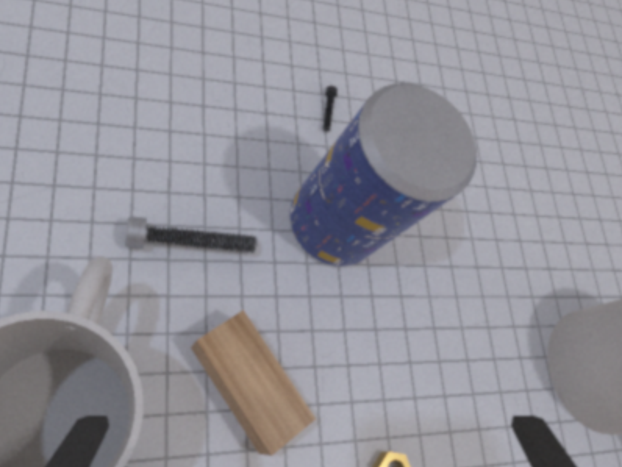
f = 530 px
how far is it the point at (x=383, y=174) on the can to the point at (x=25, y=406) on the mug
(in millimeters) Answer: 215
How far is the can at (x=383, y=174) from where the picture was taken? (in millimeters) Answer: 251
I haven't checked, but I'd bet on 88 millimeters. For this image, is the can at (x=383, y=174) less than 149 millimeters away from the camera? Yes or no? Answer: No.
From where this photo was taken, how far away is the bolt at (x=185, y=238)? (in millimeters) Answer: 319
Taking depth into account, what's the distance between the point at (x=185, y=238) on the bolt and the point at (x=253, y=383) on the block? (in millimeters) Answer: 95
